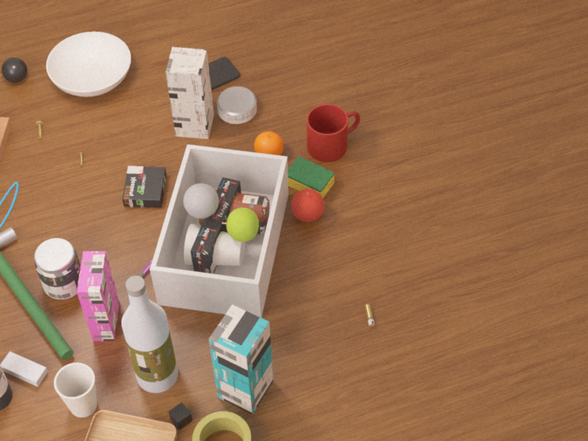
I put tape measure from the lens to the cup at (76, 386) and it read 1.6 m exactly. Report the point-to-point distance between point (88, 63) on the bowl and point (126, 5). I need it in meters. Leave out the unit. 0.17
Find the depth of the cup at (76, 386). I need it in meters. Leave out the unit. 1.6
